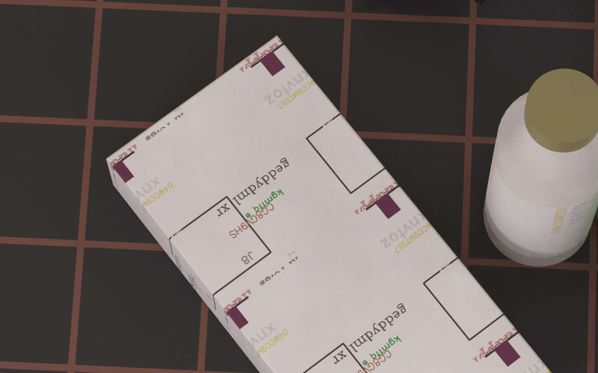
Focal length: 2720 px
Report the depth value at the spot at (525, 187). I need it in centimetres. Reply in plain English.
The spot at (525, 187) sits 108.2 cm from the camera.
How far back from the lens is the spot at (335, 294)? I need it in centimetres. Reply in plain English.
Measured from the camera, the spot at (335, 294) is 113.8 cm away.
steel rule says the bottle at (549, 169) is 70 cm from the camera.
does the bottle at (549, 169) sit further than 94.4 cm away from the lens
No.
